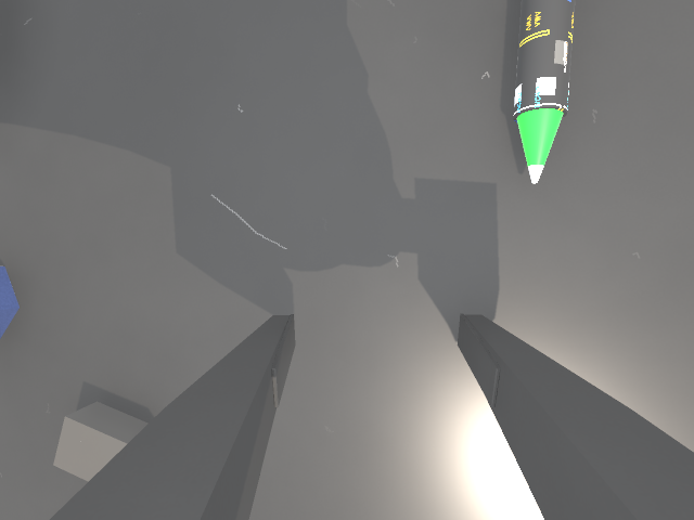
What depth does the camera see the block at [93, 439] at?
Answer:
0.155m.
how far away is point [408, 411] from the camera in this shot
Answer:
0.147m.
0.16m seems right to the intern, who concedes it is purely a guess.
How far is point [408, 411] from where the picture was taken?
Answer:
0.147m.
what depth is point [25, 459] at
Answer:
0.182m.
